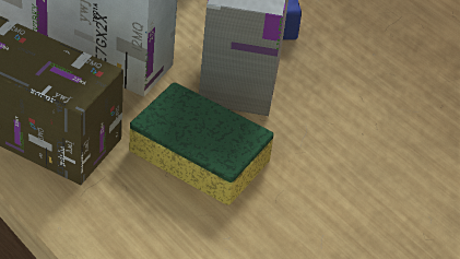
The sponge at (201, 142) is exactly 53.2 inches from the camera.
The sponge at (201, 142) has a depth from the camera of 53.2 inches.
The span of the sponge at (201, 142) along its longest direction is 5.9 inches.
